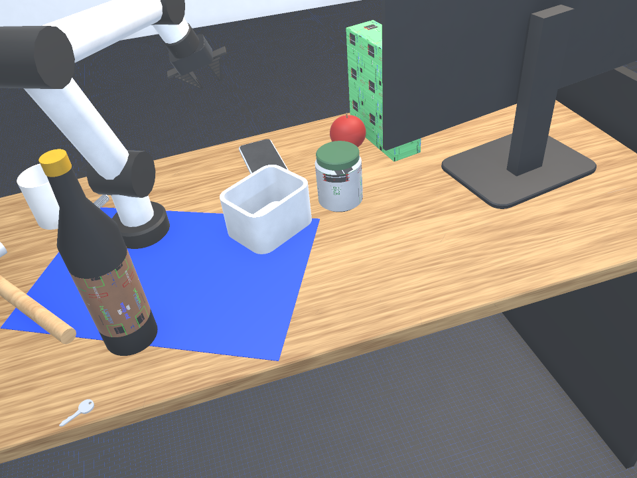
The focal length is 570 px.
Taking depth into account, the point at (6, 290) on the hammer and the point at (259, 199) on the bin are 0.43 meters apart.
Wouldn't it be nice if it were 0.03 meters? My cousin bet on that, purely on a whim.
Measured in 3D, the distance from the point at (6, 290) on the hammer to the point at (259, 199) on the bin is 0.43 meters.
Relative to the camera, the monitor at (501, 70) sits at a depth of 0.89 meters.
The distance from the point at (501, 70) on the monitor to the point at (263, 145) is 0.48 meters.
